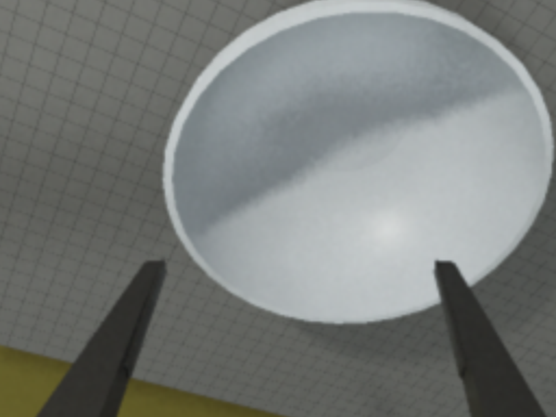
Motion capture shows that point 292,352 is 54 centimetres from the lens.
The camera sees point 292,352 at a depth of 54 centimetres.
